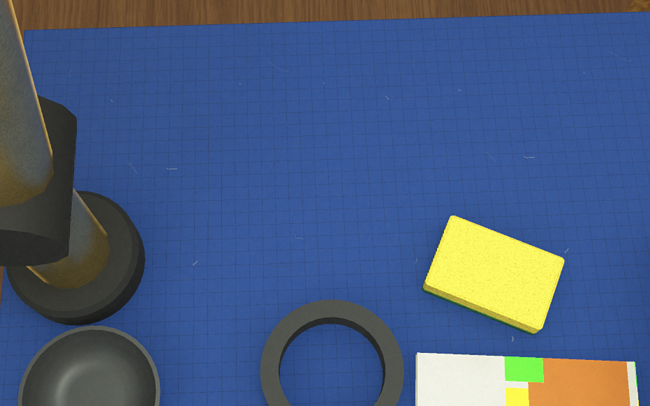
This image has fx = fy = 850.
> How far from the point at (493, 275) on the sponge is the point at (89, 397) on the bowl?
12.1 inches.
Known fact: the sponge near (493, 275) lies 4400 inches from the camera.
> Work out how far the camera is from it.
Roughly 24.8 inches. The 4400 inches figure must have the wrong number or unit.
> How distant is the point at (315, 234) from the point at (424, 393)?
5.8 inches.
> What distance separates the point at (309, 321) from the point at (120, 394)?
5.8 inches.
